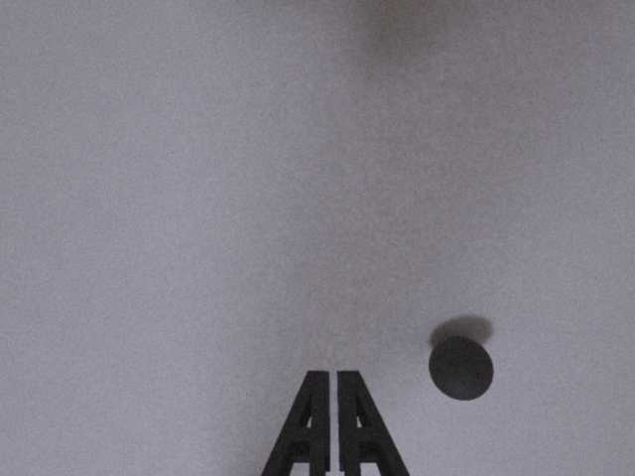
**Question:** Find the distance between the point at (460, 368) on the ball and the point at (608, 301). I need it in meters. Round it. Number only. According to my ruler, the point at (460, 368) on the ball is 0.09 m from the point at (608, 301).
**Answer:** 0.09

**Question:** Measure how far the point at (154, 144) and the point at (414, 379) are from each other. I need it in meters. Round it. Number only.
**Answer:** 0.21

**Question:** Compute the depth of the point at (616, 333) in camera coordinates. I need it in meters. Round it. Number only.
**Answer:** 0.23

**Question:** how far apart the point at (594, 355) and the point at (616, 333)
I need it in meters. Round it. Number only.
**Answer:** 0.02

